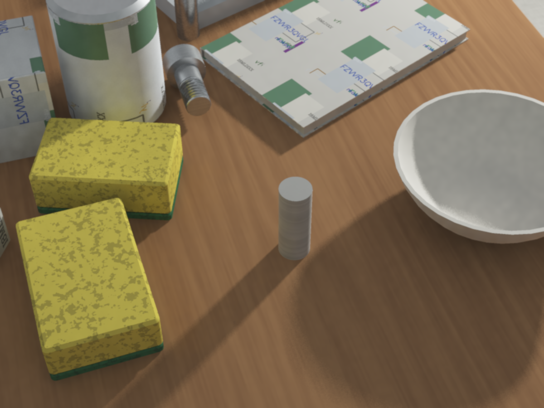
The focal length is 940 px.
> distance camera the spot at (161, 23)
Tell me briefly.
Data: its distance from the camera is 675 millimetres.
Depth: 675 millimetres.
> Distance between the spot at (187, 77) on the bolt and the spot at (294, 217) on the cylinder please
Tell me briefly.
It comes to 150 millimetres.
